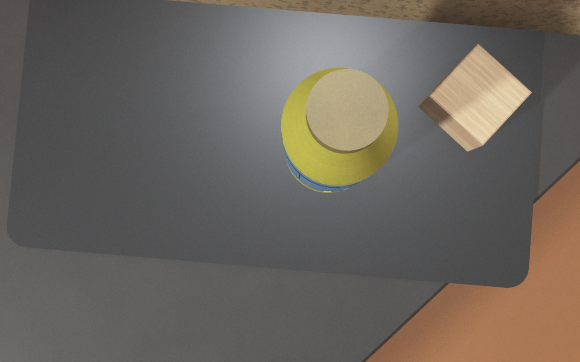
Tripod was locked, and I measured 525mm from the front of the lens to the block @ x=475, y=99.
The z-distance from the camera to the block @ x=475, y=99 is 525mm.
